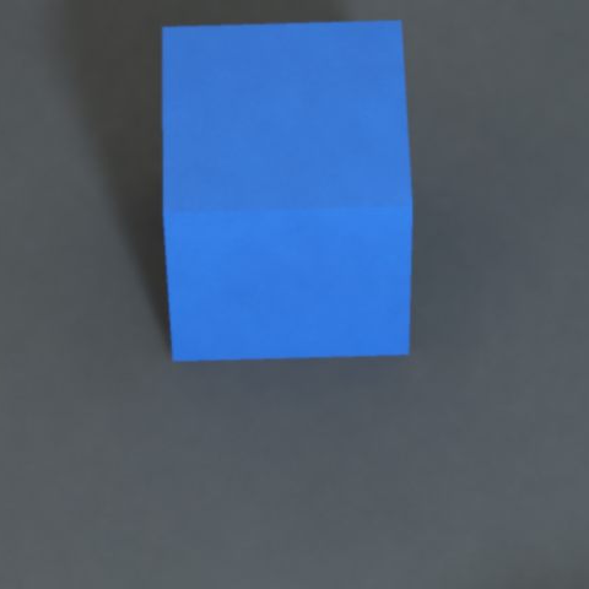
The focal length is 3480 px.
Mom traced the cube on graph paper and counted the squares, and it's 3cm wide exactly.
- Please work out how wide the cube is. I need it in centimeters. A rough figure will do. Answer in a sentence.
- The cube measures 3cm across.
